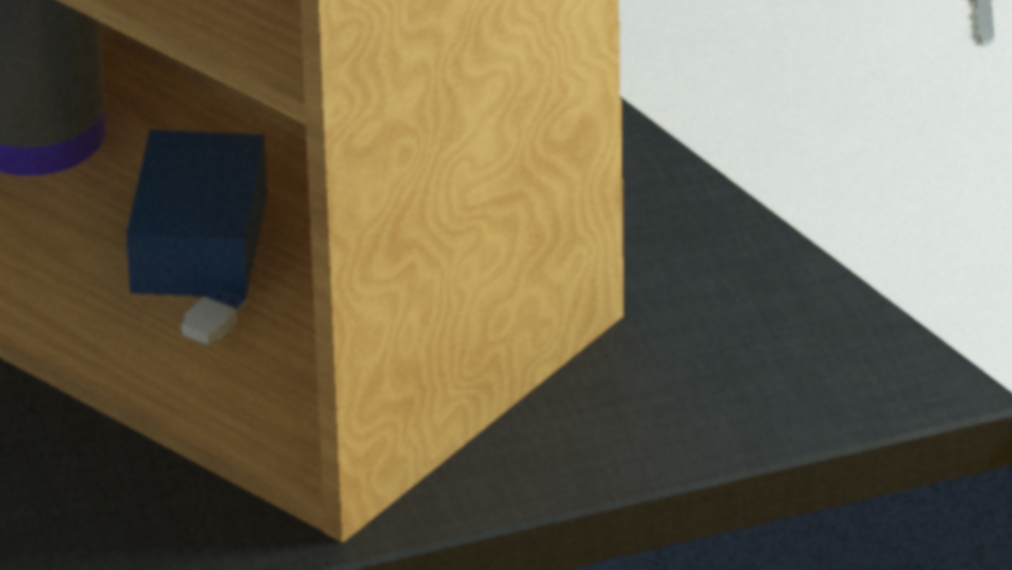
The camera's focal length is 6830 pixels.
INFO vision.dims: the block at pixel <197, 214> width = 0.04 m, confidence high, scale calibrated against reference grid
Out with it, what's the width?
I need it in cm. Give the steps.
Real size = 4.0 cm (as stated)
There's nothing to calculate: the width is 4.0 cm.
